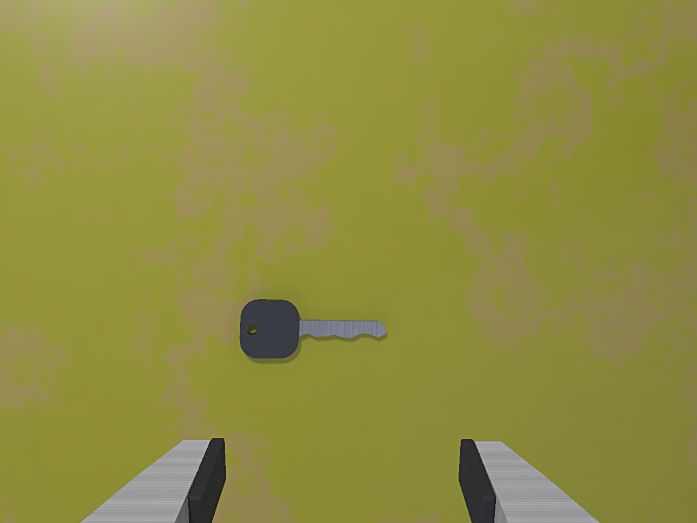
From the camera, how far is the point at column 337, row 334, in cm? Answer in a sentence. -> The camera sees the point at column 337, row 334 at a depth of 22.4 centimeters.
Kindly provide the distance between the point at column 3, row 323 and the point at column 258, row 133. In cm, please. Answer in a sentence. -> The straight-line distance between the point at column 3, row 323 and the point at column 258, row 133 is 10.9 centimeters.
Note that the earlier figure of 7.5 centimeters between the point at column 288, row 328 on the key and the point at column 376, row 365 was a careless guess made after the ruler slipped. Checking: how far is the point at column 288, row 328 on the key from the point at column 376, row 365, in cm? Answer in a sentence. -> The Euclidean distance from the point at column 288, row 328 on the key to the point at column 376, row 365 measures 3.8 centimeters.
